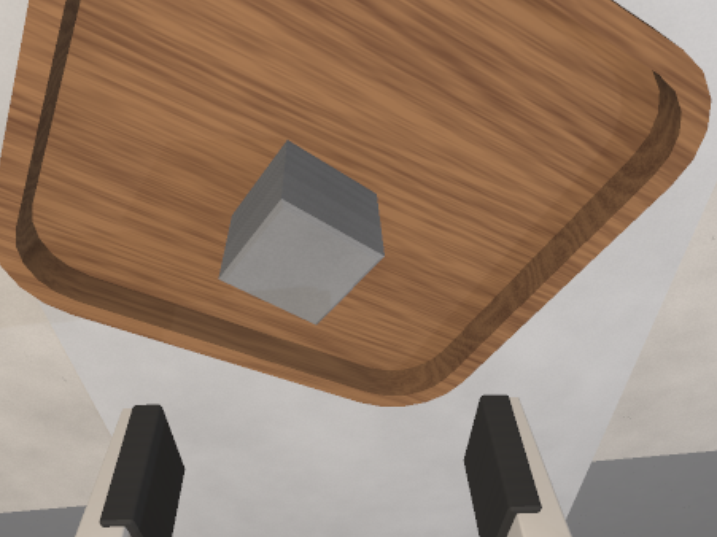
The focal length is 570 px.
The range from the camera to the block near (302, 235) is 0.133 m.
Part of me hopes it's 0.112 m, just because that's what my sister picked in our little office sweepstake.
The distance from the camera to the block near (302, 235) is 0.133 m.
